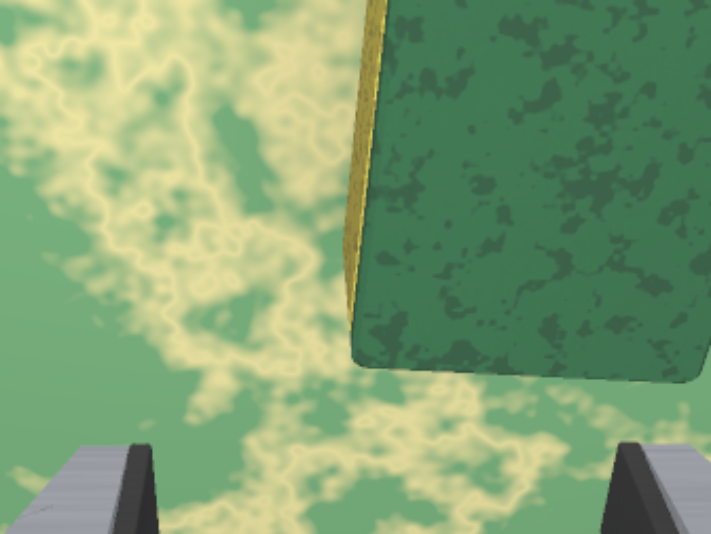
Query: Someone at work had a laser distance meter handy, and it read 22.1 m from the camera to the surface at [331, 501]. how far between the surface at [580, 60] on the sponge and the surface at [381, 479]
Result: My estimate is 11.7 centimeters.
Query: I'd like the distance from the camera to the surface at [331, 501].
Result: It looks closer to 22.1 centimeters, so I'd double-check that 22.1 m.
